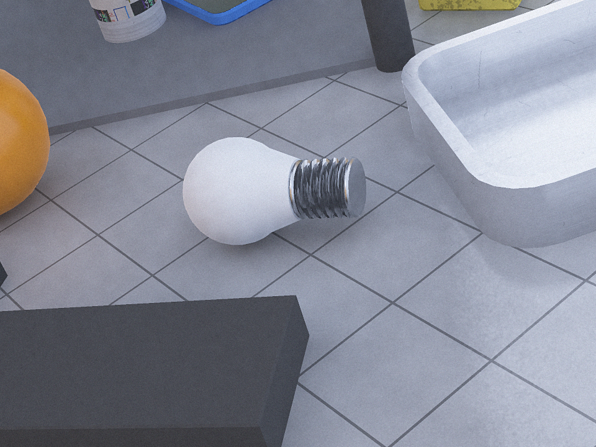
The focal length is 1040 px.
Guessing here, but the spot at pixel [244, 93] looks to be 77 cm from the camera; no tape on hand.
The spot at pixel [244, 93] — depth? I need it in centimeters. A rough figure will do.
57 cm
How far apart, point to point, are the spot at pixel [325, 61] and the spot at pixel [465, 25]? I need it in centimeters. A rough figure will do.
8 cm
